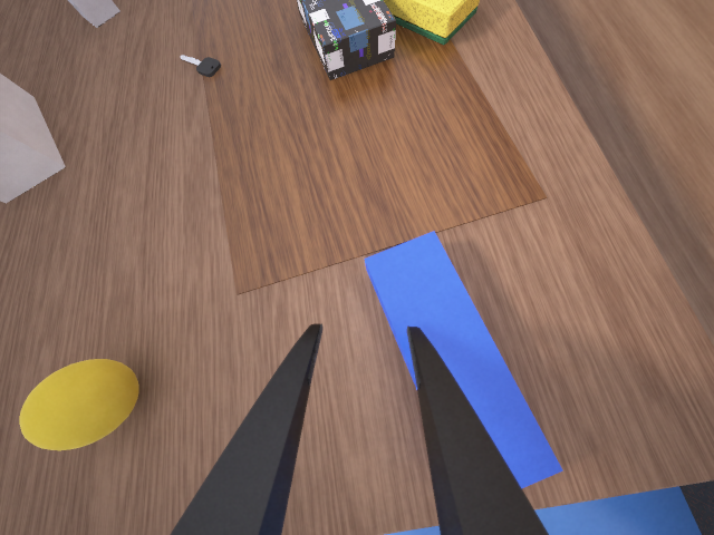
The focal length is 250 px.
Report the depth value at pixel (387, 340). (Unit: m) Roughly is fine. ~0.2 m
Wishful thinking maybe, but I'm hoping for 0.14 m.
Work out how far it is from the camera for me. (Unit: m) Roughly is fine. ~0.2 m
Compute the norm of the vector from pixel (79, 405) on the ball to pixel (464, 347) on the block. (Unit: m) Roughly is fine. ~0.25 m
